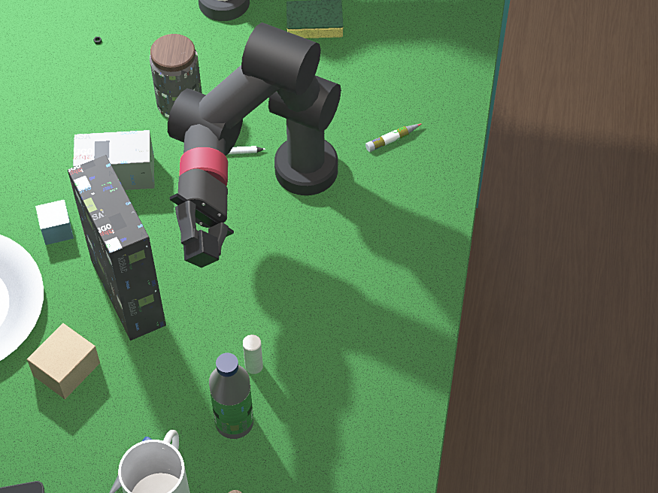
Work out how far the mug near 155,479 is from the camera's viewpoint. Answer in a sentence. The z-distance from the camera to the mug near 155,479 is 1.96 m.
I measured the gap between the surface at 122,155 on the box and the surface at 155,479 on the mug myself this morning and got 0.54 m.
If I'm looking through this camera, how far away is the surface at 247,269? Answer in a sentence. The surface at 247,269 is at a depth of 2.17 m.
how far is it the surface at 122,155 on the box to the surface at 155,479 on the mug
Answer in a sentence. The straight-line distance between the surface at 122,155 on the box and the surface at 155,479 on the mug is 0.54 m.
